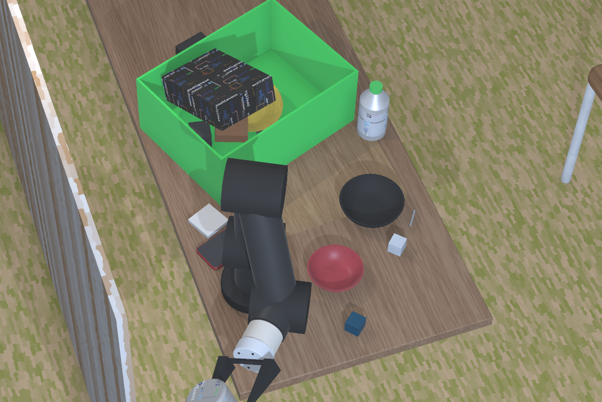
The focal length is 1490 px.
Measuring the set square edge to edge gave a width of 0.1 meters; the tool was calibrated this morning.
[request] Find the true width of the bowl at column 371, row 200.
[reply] 0.14 meters
